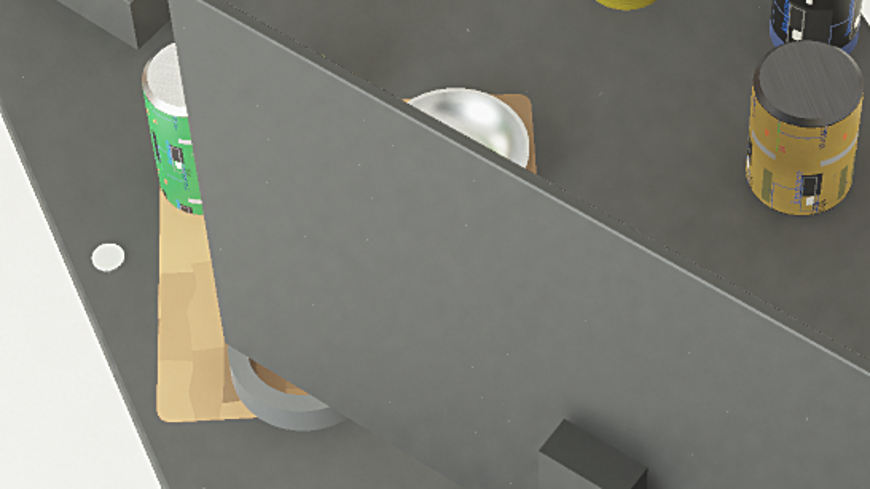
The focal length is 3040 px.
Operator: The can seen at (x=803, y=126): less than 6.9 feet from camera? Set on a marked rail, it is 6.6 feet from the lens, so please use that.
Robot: Yes
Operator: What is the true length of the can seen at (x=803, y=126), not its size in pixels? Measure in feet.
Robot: Around 0.4 feet
